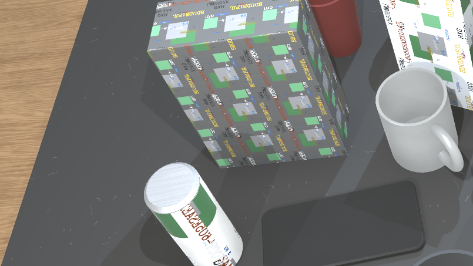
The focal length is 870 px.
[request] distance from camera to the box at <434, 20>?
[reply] Close to 831 mm.
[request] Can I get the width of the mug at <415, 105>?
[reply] Around 68 mm, I'd say.
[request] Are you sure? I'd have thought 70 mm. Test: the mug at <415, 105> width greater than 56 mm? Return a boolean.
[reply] True
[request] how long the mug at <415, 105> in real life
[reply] About 108 mm.
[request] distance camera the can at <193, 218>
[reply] 788 mm.
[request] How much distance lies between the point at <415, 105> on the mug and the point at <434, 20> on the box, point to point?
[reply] The distance is about 123 mm.
